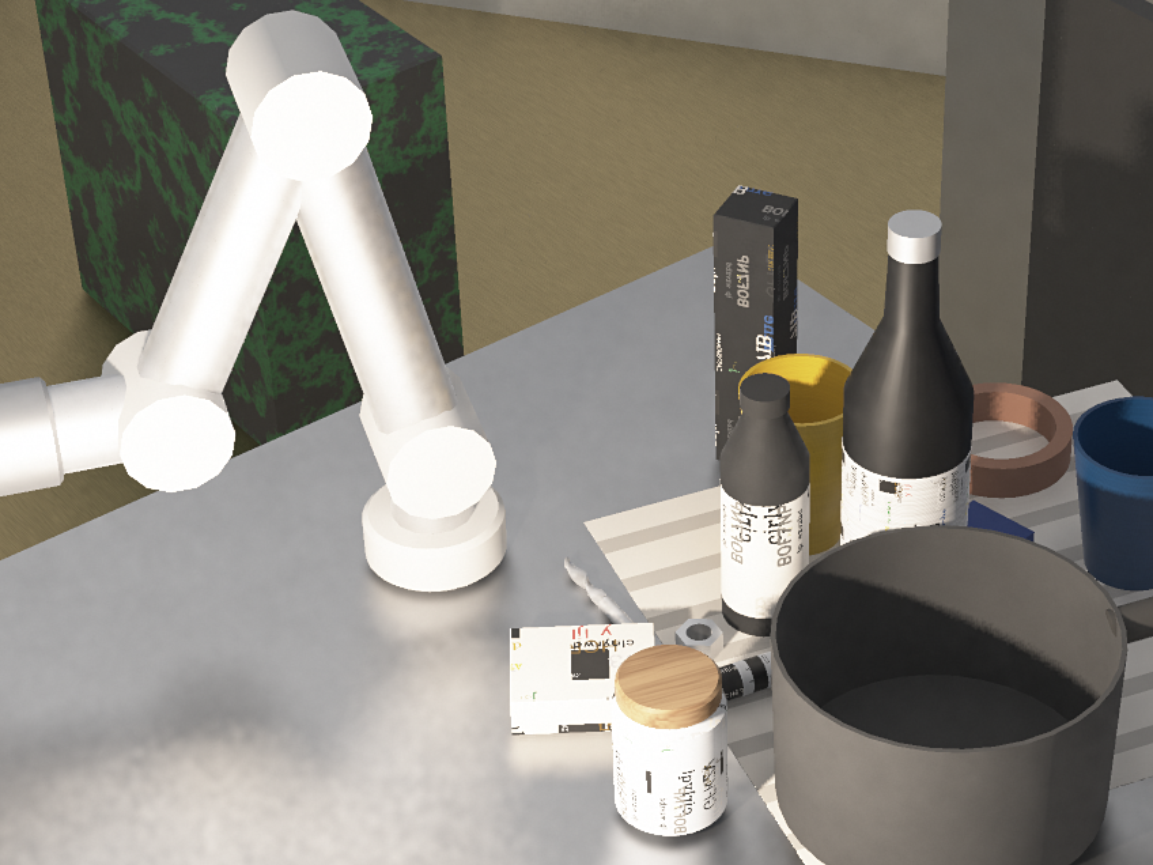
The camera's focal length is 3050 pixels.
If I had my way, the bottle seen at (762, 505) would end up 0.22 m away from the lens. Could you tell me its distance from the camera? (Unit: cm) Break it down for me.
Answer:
Real size ≈ 5.3 cm
Opposite edges: (721, 504), (808, 504)
Size in pixels = 808 - 721 = 87 px
Distance from the camera = focal length · real size / size in pixels = 3050 · 5.3 / 87 = 185.8 cm
